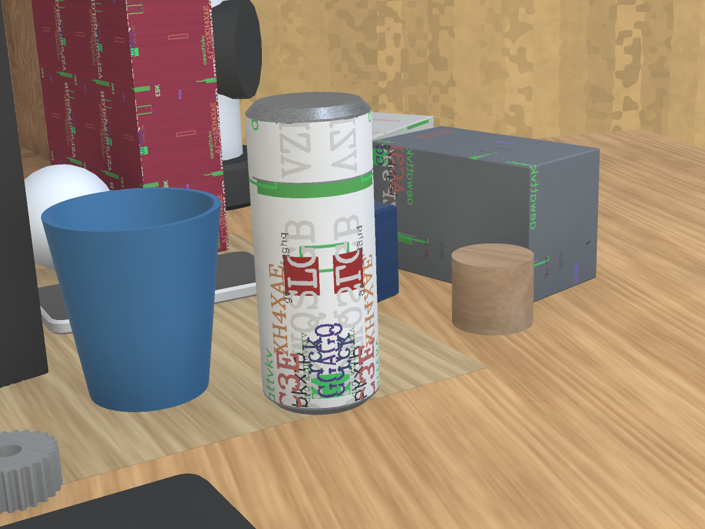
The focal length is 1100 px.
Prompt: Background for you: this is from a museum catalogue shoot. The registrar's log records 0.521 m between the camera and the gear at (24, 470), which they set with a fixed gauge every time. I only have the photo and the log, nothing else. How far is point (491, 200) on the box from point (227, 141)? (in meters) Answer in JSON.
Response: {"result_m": 0.374}

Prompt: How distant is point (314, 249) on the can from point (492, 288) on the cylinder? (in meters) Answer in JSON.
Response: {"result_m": 0.173}

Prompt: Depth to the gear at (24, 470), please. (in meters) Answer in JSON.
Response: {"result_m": 0.521}

